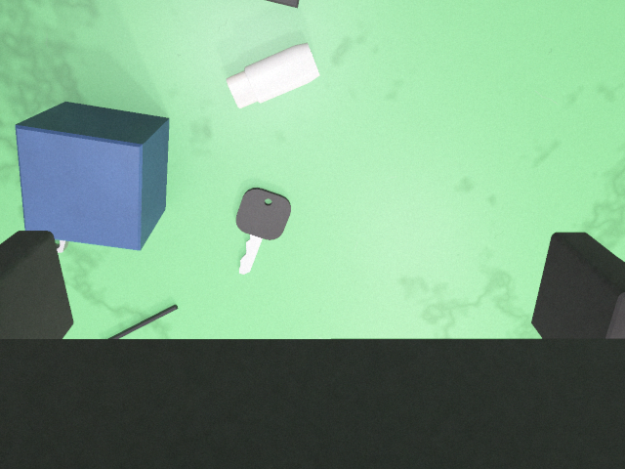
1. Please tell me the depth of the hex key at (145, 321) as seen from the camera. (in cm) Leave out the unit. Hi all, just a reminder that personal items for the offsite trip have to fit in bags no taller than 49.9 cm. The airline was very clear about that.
29
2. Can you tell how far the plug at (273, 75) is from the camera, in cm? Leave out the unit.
22.3
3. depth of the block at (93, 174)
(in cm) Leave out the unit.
20.1
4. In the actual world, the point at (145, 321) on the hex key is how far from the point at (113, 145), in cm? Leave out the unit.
13.1
